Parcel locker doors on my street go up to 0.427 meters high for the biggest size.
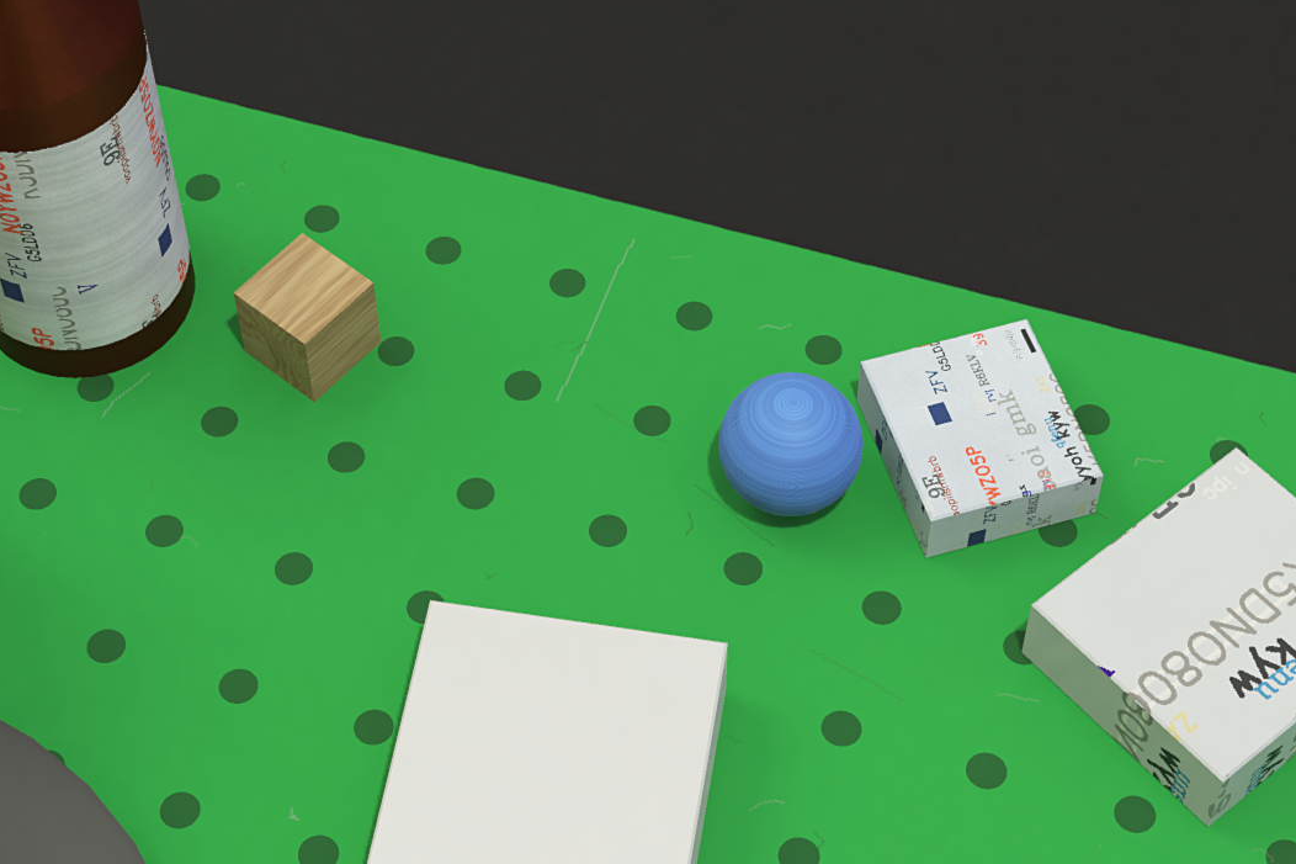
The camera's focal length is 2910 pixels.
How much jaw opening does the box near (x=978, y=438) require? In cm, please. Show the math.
Depth ≈ 87.1 cm
Edges: (885, 462), (1071, 412)
Apparent size = √((1071 − 885)² + (462 − 412)²) = 193 px
Actual size = depth × apparent size / focal length = 87.1 × 193 / 2910 = 5.8 cm
